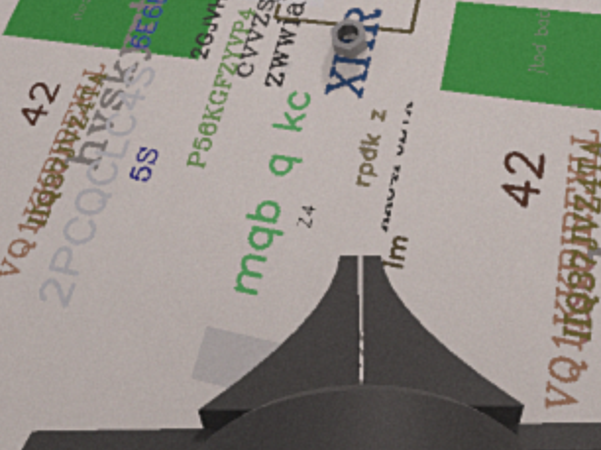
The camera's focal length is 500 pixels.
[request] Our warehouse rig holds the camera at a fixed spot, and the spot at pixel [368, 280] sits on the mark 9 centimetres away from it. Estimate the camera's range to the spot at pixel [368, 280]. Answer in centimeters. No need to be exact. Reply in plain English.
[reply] From what you told me, 9 centimetres.
